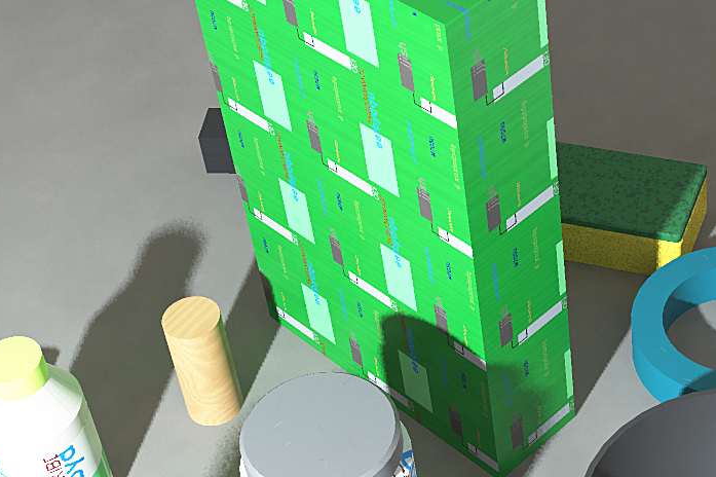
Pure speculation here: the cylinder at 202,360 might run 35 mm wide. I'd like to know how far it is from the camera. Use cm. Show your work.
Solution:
Actual size ≈ 2.9 cm
Edges: (175, 368), (230, 353)
Size in pixels = √((230 − 175)² + (368 − 353)²) = 57 px
Focal length ≈ 1750 px
Depth = focal length × actual size / size in pixels = 1750 × 2.9 / 57 = 89.0 cm
